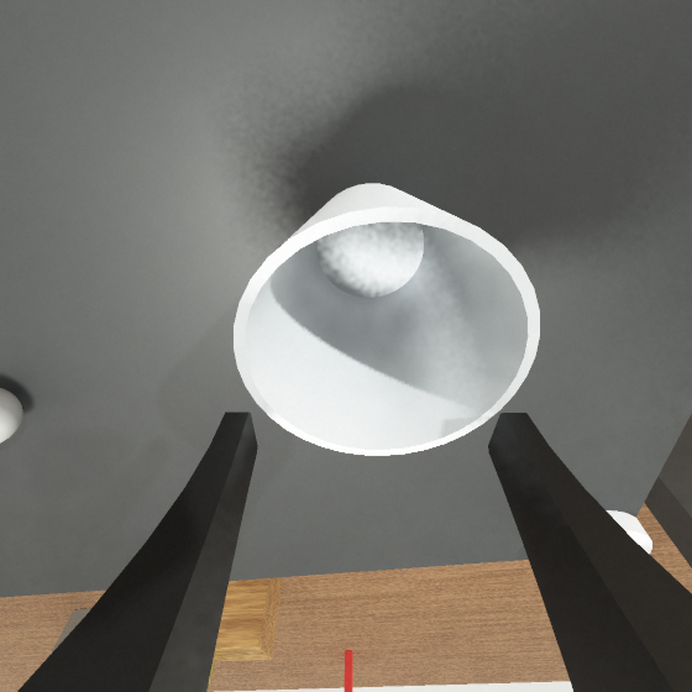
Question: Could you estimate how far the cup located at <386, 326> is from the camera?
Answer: 16.4 cm

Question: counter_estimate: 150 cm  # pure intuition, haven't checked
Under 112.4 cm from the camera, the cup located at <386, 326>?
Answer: yes

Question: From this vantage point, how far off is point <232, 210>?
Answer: 16.2 cm

